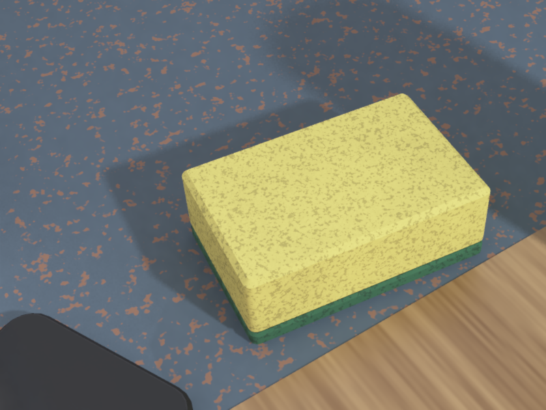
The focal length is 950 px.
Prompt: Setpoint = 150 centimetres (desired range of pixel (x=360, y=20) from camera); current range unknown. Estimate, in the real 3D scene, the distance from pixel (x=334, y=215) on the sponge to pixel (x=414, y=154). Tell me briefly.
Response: They're about 4 centimetres apart.

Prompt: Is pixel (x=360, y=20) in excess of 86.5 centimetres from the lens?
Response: No.

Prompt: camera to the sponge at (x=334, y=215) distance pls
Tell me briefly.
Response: Around 31.8 centimetres.

